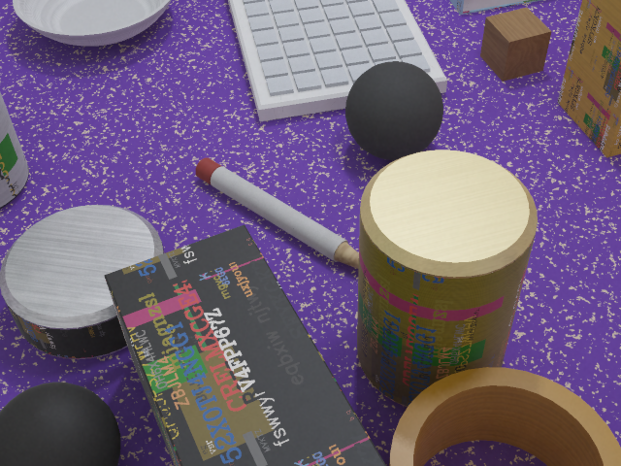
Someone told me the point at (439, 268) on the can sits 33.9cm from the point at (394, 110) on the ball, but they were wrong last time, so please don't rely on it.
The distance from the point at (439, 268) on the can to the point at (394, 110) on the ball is 18cm.
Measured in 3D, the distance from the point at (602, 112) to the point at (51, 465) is 37.6cm.
